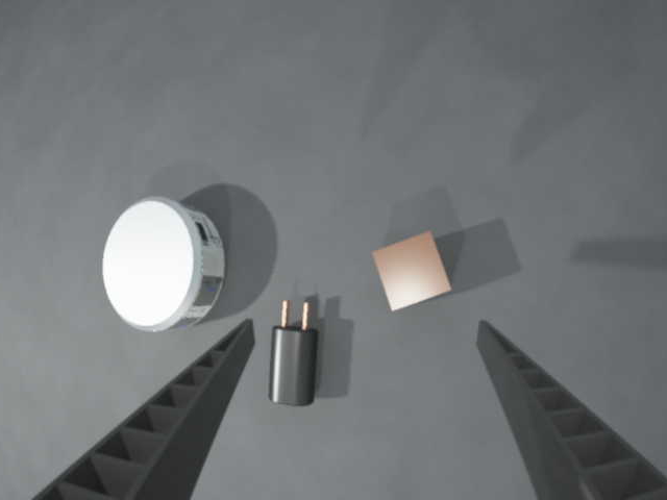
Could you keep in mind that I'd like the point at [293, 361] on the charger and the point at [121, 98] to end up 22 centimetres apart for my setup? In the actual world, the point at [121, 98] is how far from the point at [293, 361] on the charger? 26.7 centimetres.
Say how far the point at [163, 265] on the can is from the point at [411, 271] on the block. 14.5 centimetres.
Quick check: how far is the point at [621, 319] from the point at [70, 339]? 40.8 centimetres.
